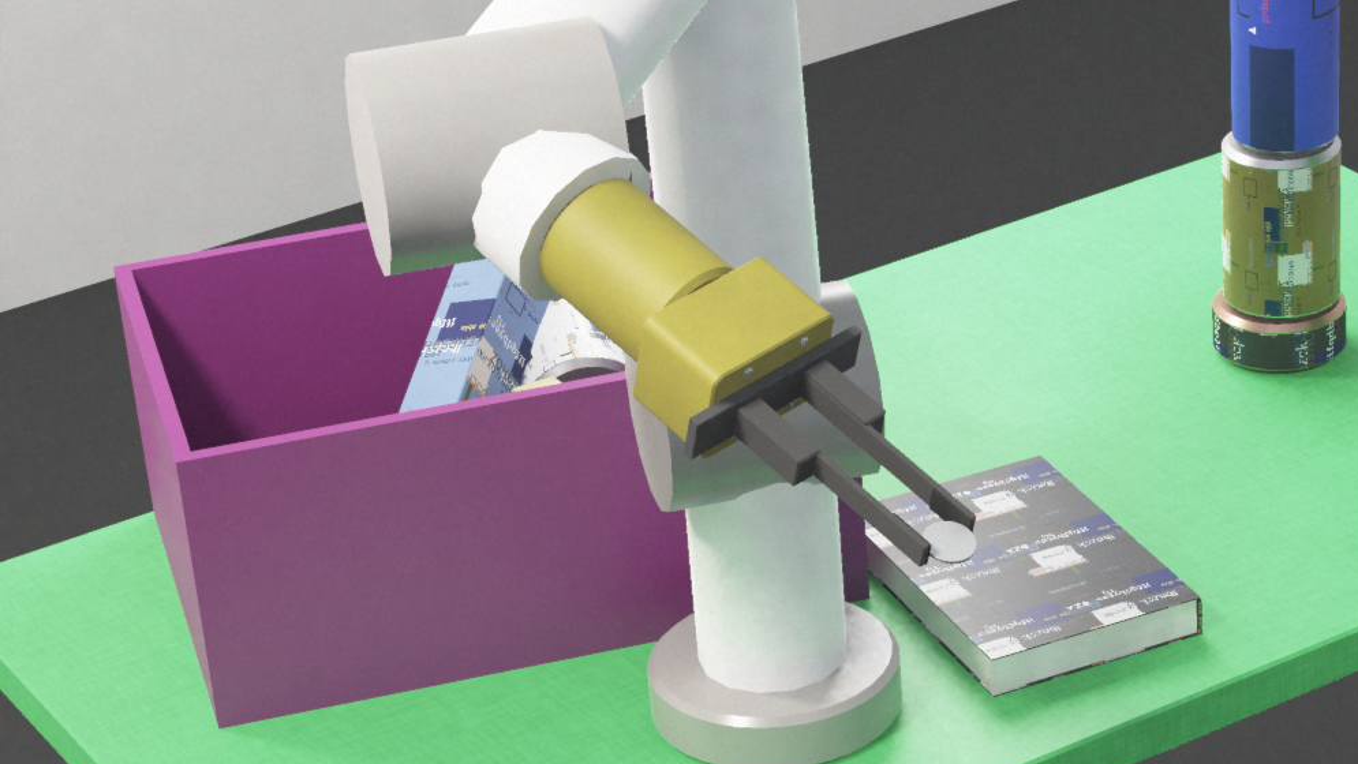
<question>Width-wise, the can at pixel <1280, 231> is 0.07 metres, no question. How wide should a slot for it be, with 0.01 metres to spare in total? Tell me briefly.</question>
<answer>It works out to 0.08 metres.</answer>
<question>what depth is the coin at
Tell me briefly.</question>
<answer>The camera is 1.7 metres from the coin.</answer>
